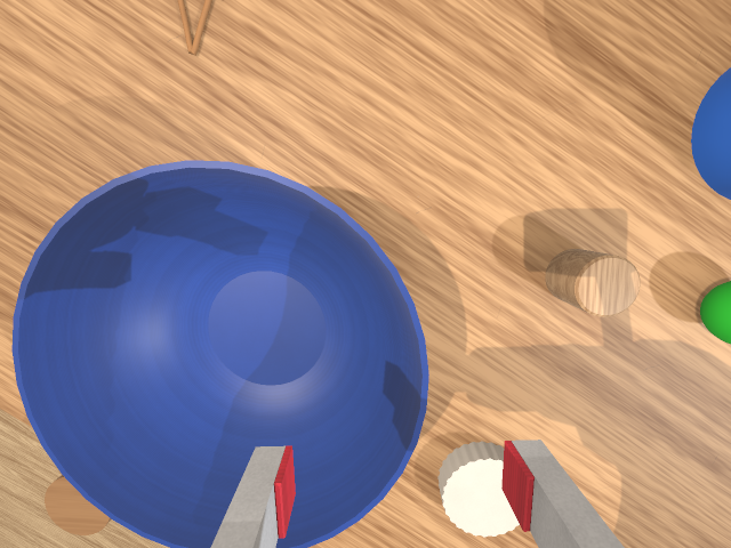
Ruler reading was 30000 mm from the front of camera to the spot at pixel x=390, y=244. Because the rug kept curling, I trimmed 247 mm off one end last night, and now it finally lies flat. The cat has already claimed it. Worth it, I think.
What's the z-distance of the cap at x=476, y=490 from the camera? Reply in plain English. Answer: It's about 231 mm away.
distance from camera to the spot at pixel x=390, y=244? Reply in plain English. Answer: That 30000 mm doesn't fit this picture. I'd estimate 224 mm.
